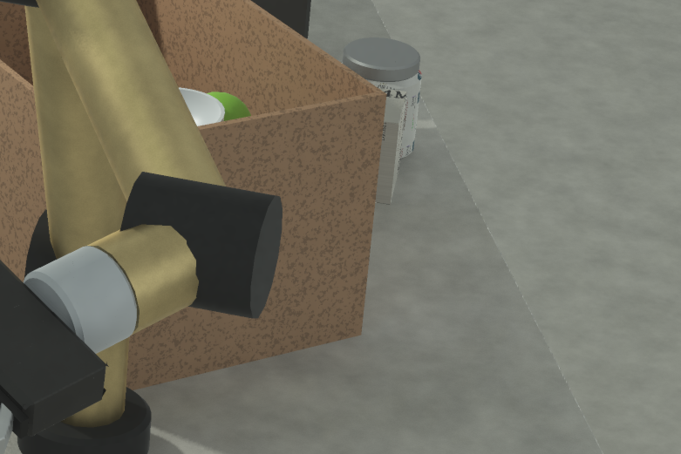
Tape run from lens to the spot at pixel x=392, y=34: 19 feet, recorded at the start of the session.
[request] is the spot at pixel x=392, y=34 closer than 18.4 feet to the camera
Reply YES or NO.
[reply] NO
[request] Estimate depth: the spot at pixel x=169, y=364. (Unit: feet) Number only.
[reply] 8.4
